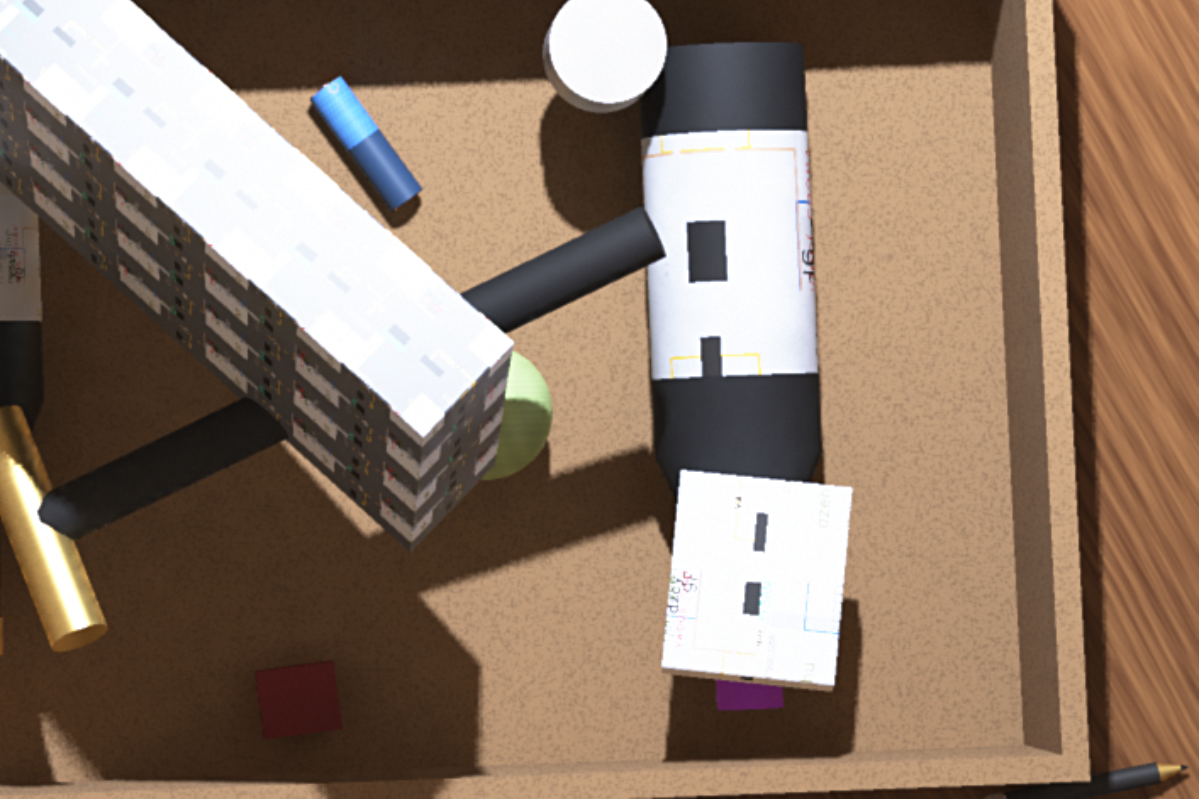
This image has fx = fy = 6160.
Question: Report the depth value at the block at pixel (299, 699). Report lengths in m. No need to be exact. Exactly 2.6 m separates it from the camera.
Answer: 2.6

